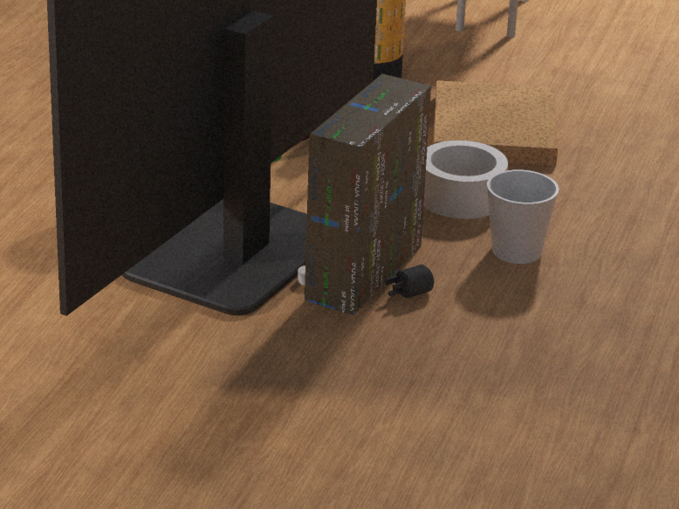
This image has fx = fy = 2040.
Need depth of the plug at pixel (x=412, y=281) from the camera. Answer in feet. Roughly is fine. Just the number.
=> 7
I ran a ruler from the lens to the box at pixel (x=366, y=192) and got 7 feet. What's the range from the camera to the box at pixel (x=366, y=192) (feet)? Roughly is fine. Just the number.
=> 7
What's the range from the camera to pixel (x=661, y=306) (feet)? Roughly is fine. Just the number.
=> 7
